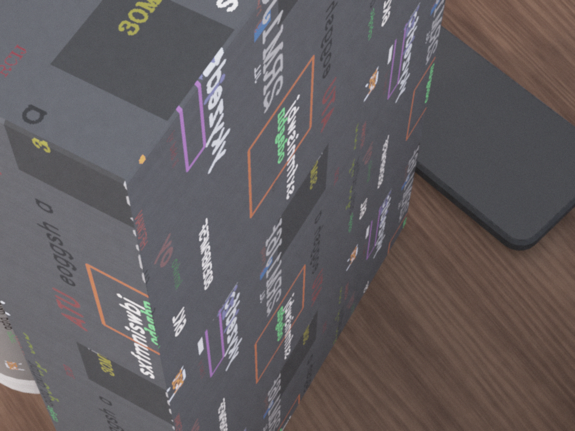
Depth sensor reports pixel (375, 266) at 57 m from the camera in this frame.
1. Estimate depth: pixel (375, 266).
Roughly 56.7 centimetres. The 57 m figure must have the wrong number or unit.
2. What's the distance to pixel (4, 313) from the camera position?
47.8 centimetres.
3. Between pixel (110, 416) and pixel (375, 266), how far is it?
19.7 centimetres.
